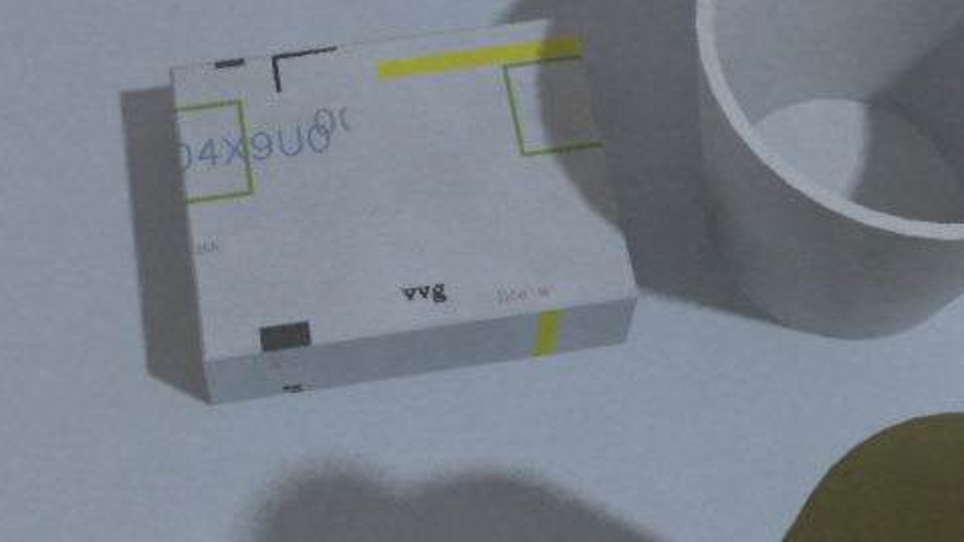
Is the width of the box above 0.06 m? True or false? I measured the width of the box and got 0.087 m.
true
